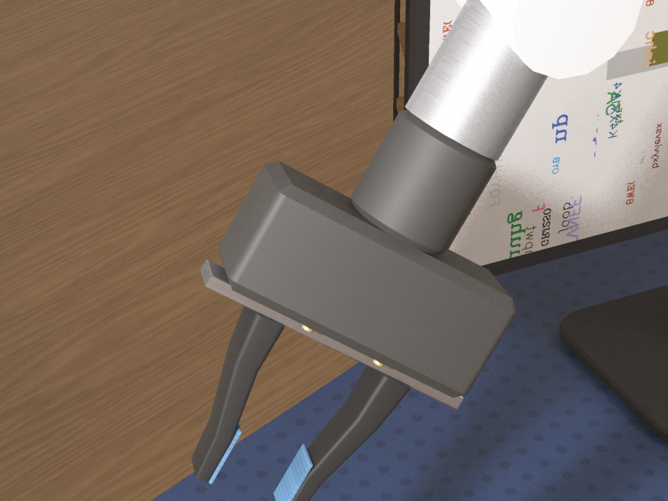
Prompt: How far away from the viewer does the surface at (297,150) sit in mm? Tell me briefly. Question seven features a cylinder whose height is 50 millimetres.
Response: Approximately 3439 millimetres.

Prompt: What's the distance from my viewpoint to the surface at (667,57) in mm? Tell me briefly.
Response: Depth: 1034 millimetres.

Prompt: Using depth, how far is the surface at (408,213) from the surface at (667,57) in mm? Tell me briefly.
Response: It's about 443 millimetres.

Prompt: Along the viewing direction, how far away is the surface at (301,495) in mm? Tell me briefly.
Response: The depth is 687 millimetres.

